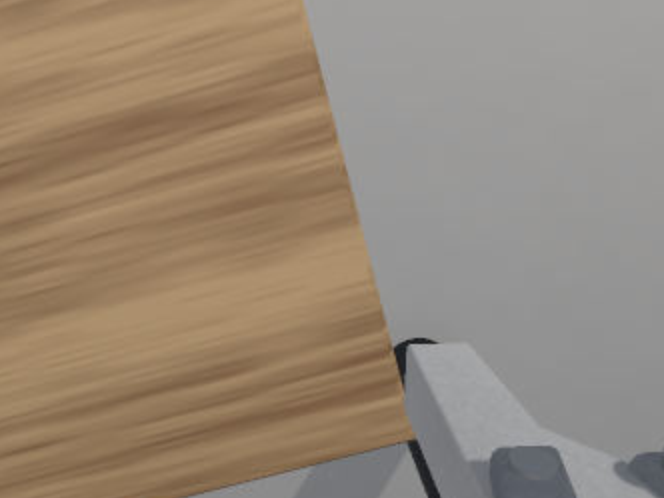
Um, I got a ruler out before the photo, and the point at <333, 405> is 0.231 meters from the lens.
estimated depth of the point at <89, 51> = 0.188 meters
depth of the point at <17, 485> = 0.228 meters
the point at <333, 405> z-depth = 0.231 meters
